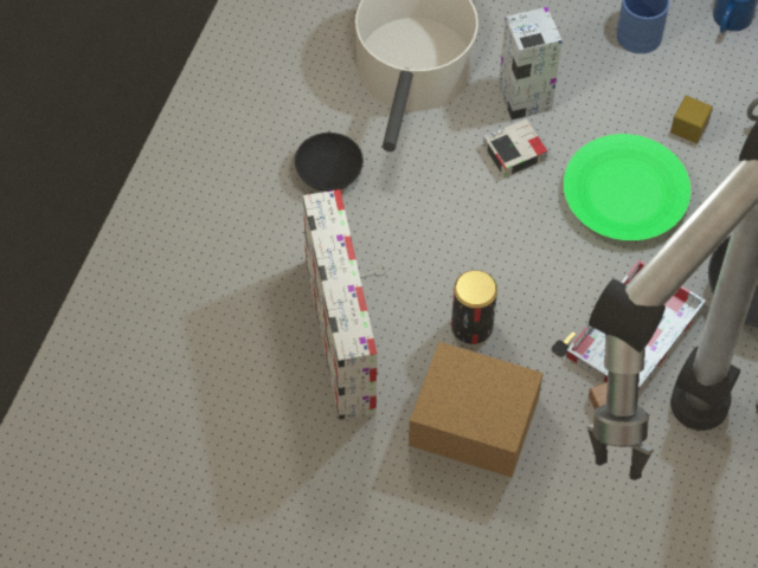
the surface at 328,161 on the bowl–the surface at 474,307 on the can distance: 0.42 m
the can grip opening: 0.06 m
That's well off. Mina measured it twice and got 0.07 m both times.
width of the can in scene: 0.07 m
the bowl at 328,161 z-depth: 3.67 m
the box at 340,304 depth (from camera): 3.29 m
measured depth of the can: 3.38 m
